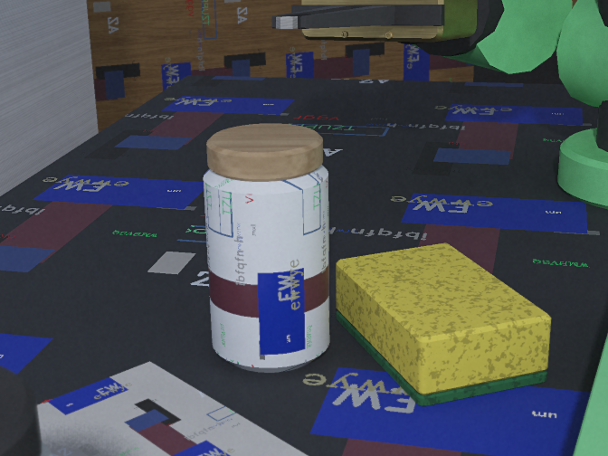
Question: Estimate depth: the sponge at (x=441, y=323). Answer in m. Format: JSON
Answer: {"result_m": 0.52}

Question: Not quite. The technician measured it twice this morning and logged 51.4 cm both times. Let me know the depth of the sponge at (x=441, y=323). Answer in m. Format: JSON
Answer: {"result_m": 0.514}

